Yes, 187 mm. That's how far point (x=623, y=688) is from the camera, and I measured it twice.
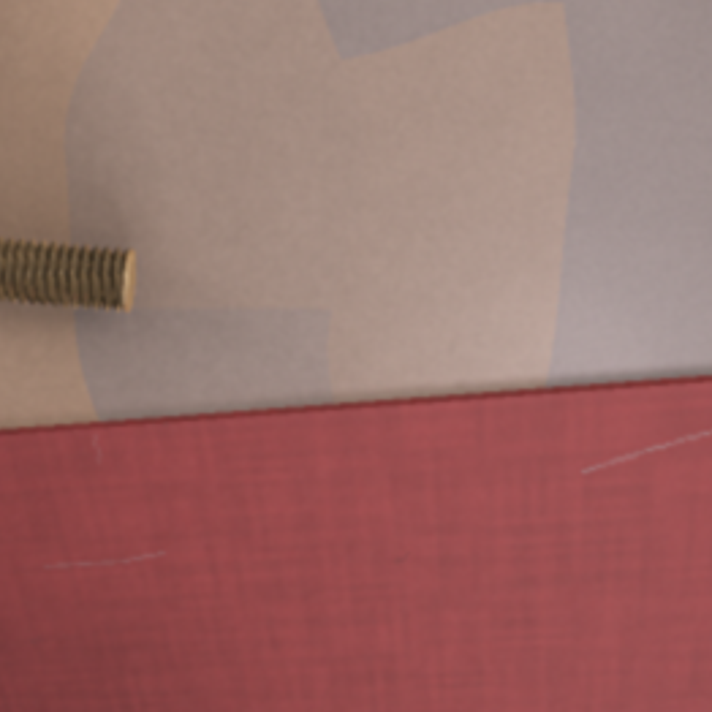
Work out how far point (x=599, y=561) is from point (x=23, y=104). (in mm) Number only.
100

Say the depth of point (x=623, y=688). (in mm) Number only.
187

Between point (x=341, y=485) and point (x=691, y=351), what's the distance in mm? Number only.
49

